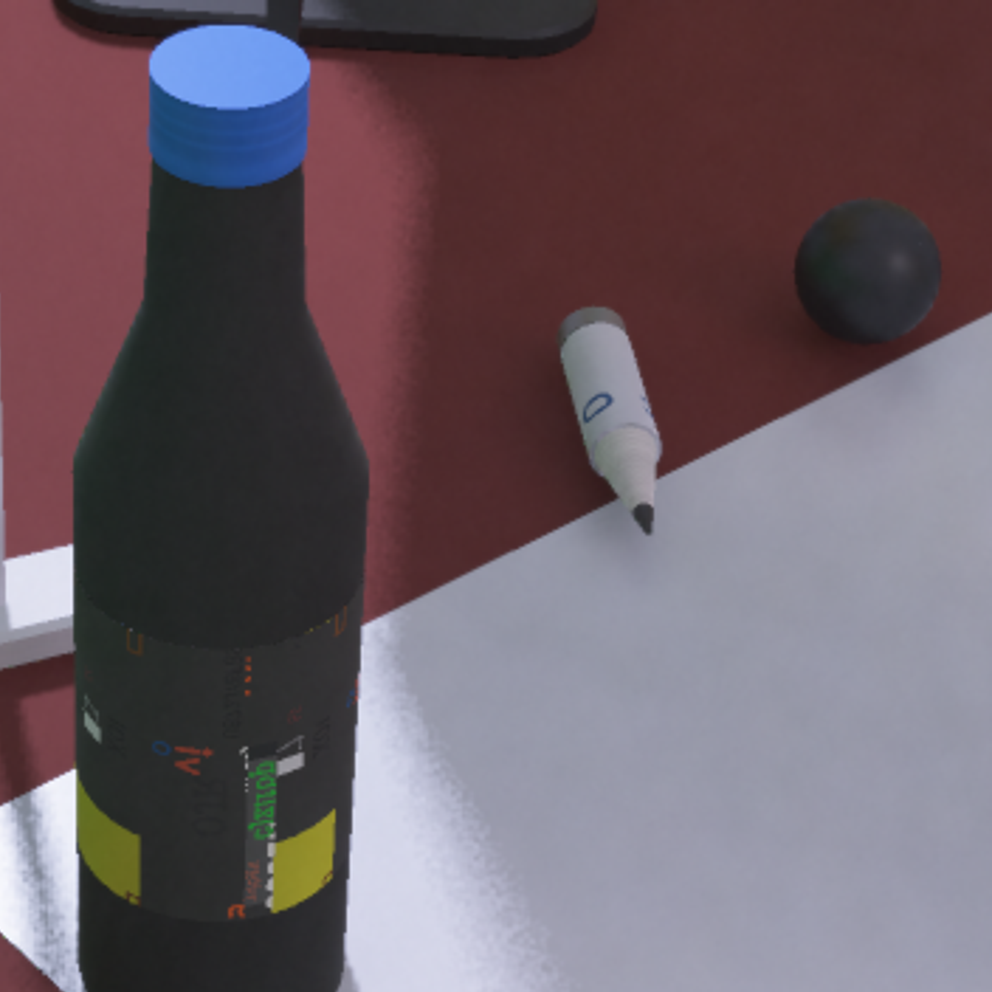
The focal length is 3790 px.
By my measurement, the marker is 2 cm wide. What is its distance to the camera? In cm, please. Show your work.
True span: about 2.0 cm (from the question)
Opposite edges: (584, 430), (649, 412)
Span in the image = sqrt((649 - 584)^2 + (430 - 412)^2) = 67 px
Depth = focal length * true span / span in the image = 3790 * 2.0 / 67 = 113.1 cm
